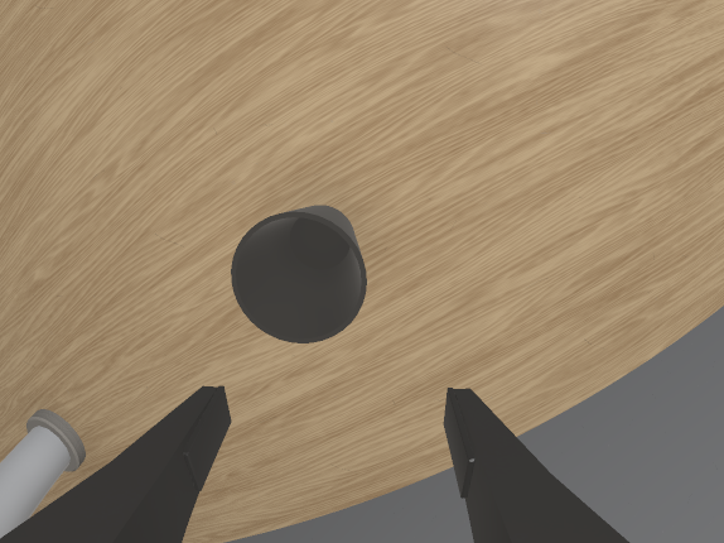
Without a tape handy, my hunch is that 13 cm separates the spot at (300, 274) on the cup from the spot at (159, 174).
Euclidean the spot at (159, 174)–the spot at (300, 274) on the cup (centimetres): 15
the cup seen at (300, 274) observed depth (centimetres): 30
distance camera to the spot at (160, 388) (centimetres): 37
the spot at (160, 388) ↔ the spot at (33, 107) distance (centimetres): 31
